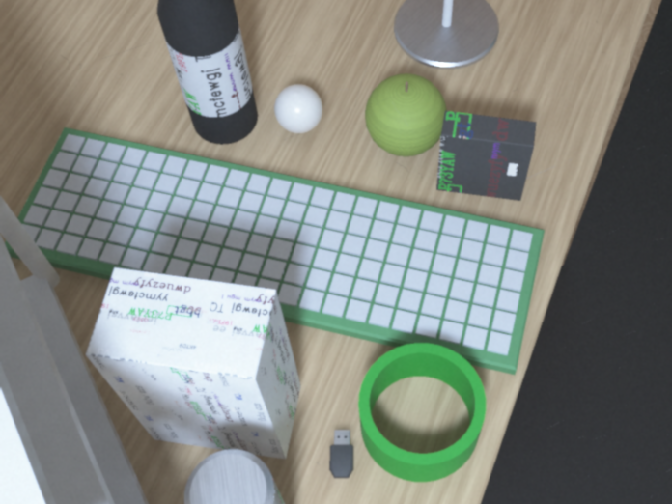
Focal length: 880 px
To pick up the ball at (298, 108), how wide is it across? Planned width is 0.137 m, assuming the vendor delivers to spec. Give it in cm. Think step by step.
Depth ~ 76.8 cm
Endpoints: (281, 125), (315, 91)
Size in pixels = sqrt((315 - 281)**2 + (125 - 91)**2) = 48 px
Physical size = depth * size in pixels / focal length = 76.8 * 48 / 880 = 4.2 cm
